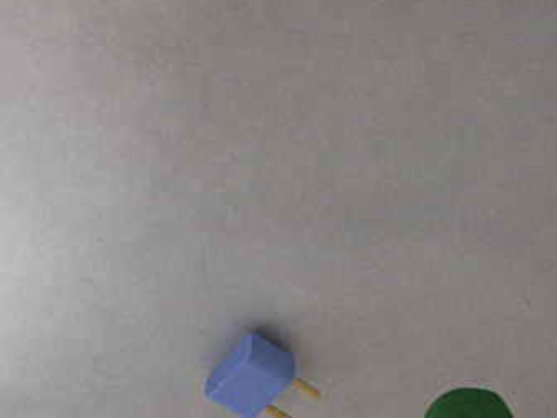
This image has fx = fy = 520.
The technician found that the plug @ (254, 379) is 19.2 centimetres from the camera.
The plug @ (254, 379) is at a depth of 19.2 centimetres.
